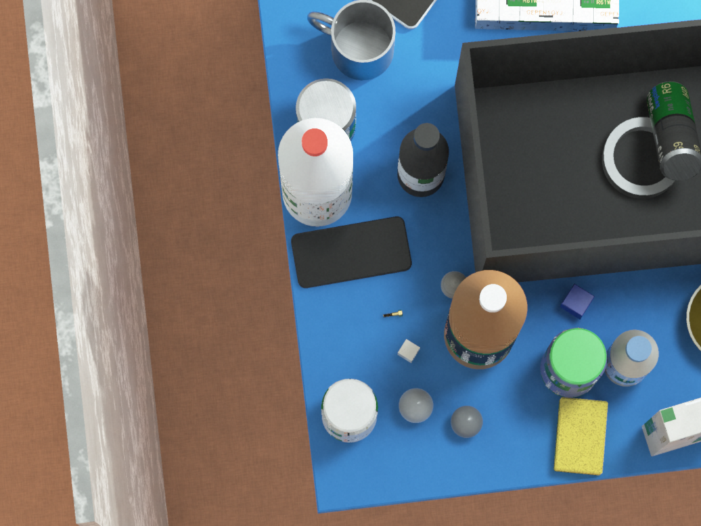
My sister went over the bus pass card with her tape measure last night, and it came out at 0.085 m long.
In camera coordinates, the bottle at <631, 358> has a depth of 3.1 m.
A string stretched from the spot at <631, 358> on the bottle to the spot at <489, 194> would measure 0.3 m.
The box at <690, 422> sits 3.1 m from the camera.
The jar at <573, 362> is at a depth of 3.1 m.
